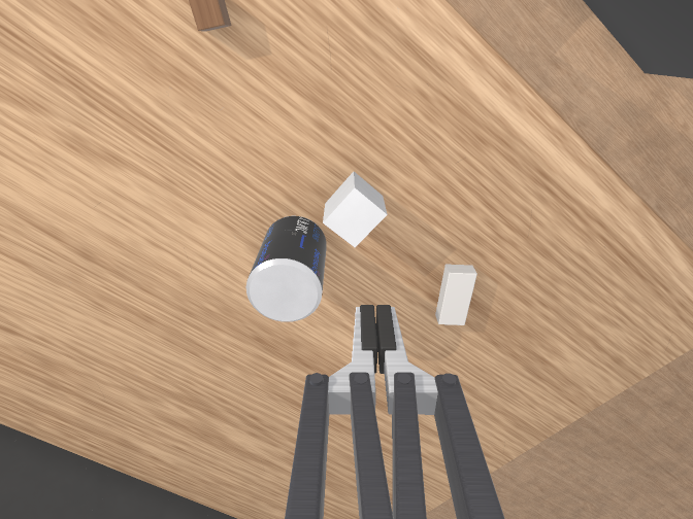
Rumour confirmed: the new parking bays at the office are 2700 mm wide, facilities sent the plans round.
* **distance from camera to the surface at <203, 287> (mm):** 507
